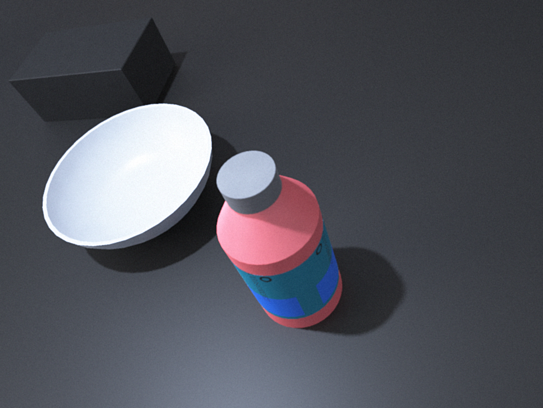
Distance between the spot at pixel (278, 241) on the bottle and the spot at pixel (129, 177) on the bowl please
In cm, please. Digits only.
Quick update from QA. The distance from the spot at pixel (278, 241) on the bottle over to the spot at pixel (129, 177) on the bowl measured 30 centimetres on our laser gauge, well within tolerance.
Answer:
30
